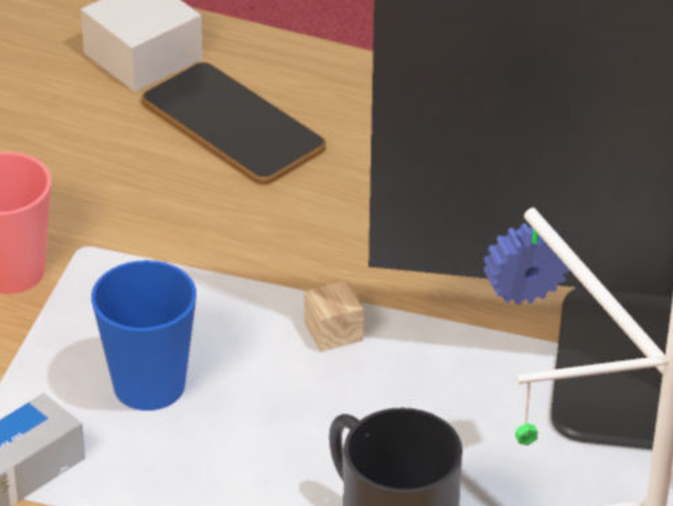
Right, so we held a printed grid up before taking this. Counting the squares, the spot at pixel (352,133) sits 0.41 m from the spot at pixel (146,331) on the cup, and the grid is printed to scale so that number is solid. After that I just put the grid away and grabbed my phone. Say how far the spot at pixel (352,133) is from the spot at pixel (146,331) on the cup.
0.41 m
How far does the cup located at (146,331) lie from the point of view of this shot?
roughly 1.85 m
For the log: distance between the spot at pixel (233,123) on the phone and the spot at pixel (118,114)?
roughly 0.11 m
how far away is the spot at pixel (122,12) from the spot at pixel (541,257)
roughly 0.64 m
